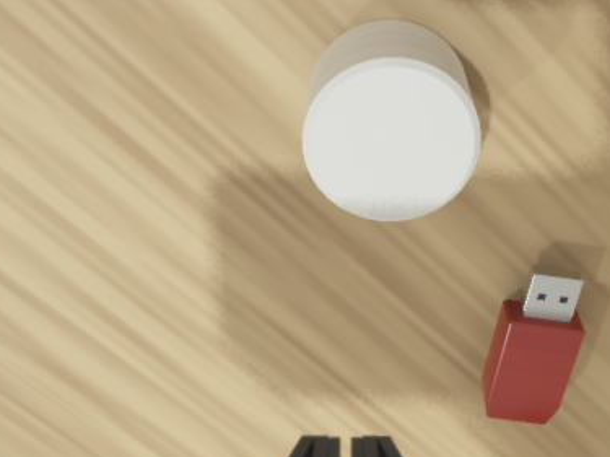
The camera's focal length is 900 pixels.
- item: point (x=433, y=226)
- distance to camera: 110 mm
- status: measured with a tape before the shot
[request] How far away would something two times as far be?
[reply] 220 mm
